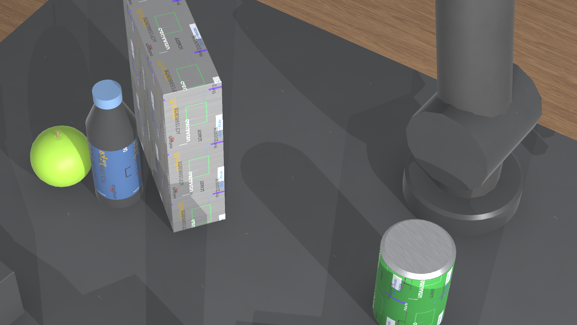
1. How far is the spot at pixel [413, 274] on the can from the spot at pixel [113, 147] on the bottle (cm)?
34
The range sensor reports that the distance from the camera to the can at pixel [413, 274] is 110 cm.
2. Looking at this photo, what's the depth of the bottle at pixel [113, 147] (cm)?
120
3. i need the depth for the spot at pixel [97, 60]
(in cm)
141
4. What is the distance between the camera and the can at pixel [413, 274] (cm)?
110
